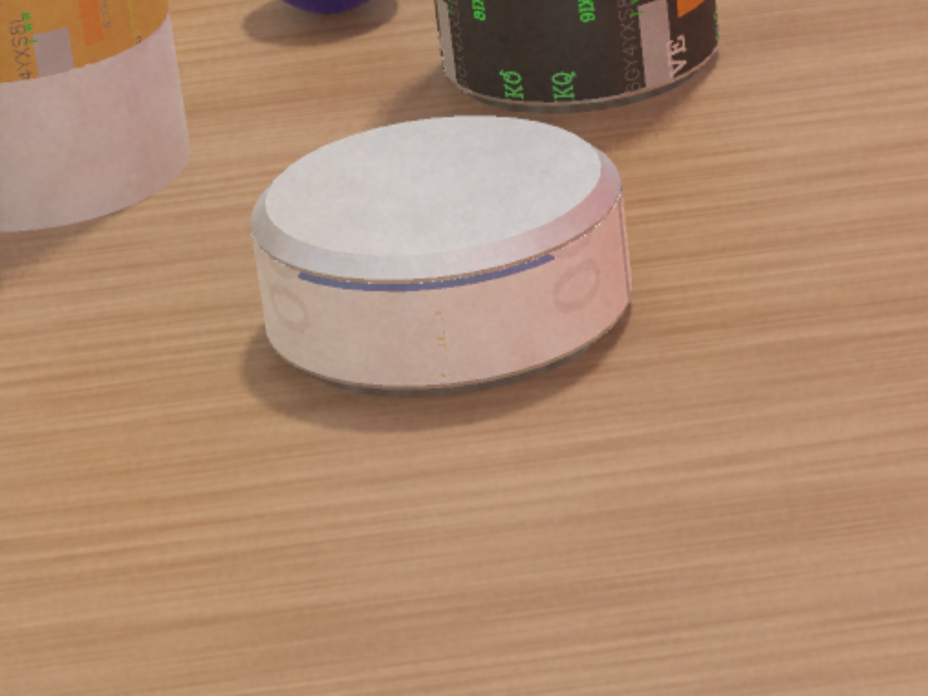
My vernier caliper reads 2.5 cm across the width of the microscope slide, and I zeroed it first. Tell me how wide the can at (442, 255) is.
8.3 cm

